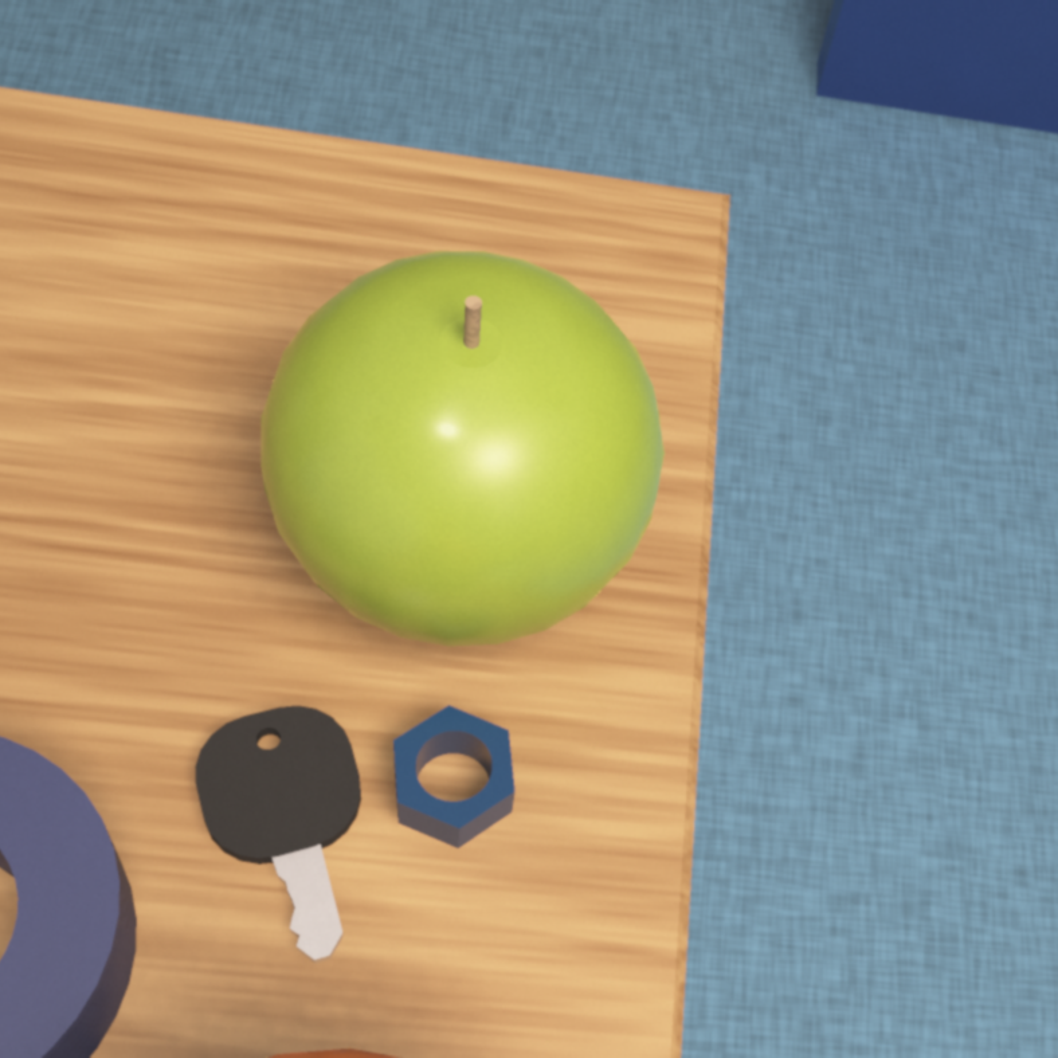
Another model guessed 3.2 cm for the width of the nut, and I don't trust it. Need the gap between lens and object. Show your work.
True size ≈ 1.9 cm
Opposite edges: (395, 780), (511, 772)
Apparent size = √((511 − 395)² + (780 − 772)²) = 116 px
Focal length ≈ 1690 px
Distance from the camera = focal length × true size / apparent size = 1690 × 1.9 / 116 = 27.7 cm
